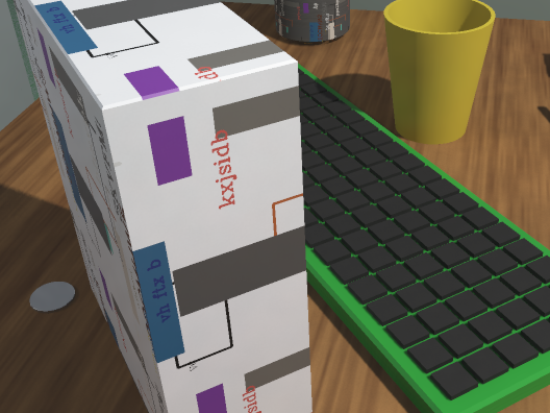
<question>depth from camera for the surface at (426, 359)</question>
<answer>35.5 centimetres</answer>
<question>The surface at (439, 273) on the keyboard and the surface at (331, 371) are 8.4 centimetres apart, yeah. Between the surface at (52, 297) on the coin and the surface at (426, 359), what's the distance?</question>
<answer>21.7 centimetres</answer>
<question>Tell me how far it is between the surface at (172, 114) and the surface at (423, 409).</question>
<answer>19.9 centimetres</answer>
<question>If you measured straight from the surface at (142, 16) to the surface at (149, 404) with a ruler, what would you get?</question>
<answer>17.5 centimetres</answer>
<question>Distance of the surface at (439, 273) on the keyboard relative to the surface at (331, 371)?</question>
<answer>8.4 centimetres</answer>
